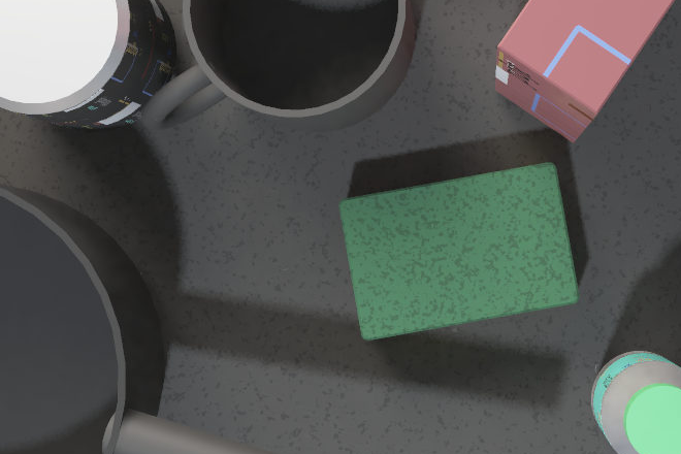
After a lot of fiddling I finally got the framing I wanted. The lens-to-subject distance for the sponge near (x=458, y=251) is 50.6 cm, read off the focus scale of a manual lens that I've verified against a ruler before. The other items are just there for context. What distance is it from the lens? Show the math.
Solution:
Depth ≈ 50.6 cm (as stated)
Answer: 50.6 cm
